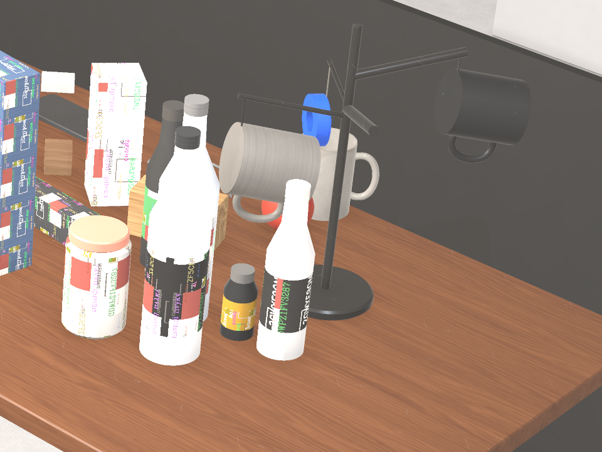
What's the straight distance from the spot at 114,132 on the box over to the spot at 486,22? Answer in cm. Approximately 325 cm.
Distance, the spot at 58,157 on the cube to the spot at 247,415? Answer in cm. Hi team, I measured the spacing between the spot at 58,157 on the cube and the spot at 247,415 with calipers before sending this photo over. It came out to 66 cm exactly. 66 cm.
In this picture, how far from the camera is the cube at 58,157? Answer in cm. Approximately 291 cm.
